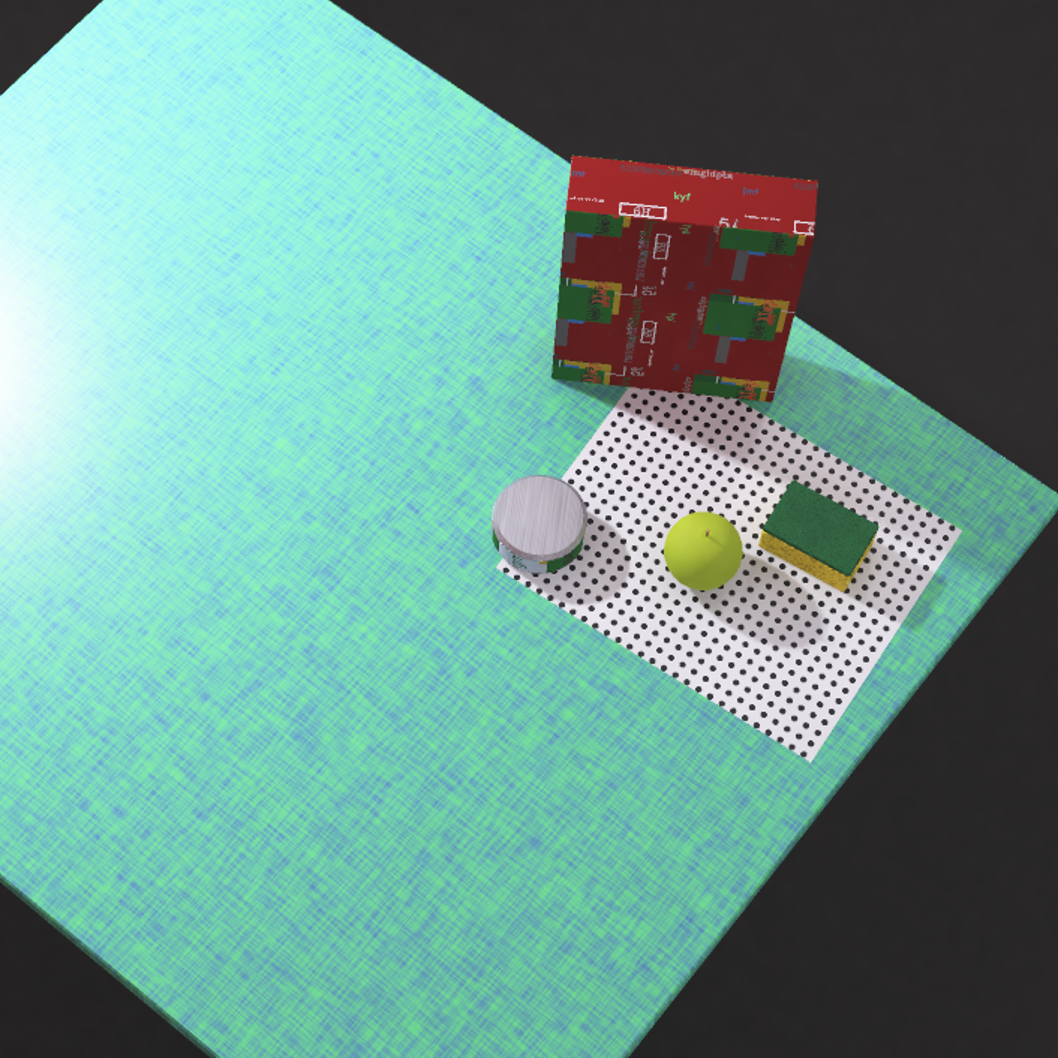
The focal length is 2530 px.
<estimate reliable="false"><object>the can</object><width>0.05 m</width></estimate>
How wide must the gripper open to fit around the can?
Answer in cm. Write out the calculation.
Depth ≈ 223.5 cm
Opposite edges: (492, 524), (586, 524)
Size in the image = 586 - 492 = 94 px
Real size = depth * size in the image / focal length = 223.5 * 94 / 2530 = 8.3 cm
